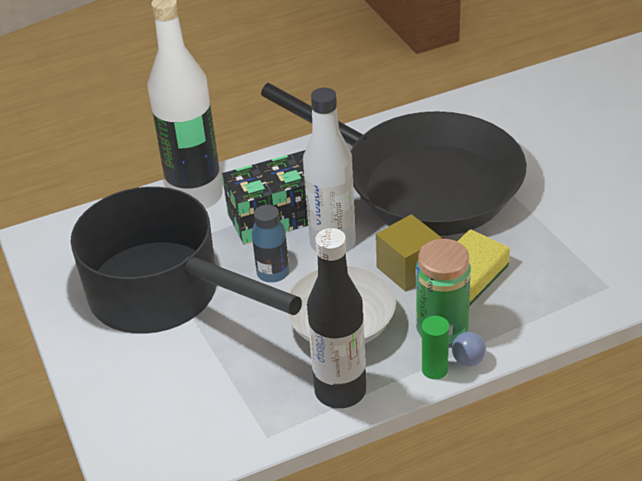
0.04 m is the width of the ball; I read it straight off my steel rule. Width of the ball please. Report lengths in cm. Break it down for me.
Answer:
Physical size = 4.0 cm (from the question)
No estimate is needed, so the answer is 4.0 cm.
